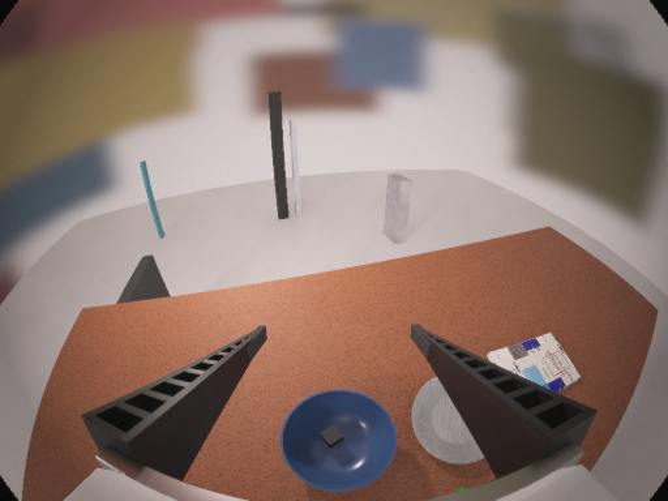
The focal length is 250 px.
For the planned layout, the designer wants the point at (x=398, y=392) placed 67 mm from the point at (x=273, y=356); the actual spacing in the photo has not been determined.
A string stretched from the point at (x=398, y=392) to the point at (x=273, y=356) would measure 215 mm.
